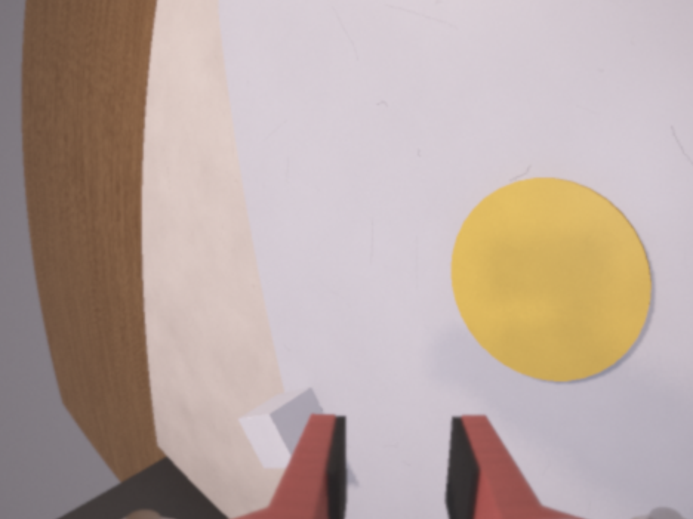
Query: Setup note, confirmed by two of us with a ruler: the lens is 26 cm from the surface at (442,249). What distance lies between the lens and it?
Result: 26 cm.
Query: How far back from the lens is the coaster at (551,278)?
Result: 22 cm.
